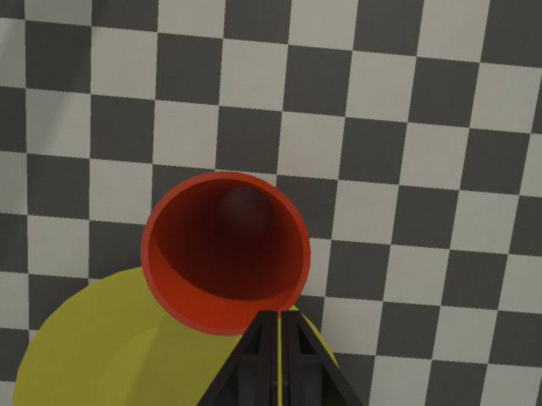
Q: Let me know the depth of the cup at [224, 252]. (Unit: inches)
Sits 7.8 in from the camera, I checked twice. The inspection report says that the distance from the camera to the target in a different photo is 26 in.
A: 7.8 in
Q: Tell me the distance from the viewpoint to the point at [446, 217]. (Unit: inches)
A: 9.1 in
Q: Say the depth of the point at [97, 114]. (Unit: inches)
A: 8.6 in
